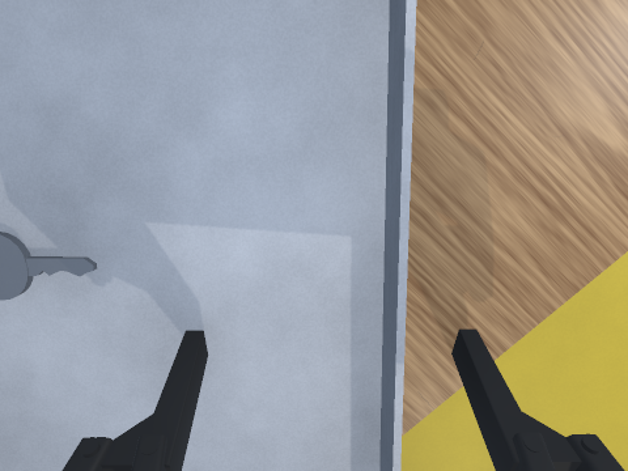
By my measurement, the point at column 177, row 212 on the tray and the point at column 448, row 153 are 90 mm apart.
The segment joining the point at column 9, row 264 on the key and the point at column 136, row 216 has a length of 47 mm.
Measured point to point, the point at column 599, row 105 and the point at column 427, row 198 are 58 mm apart.
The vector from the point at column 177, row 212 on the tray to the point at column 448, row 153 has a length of 90 mm.
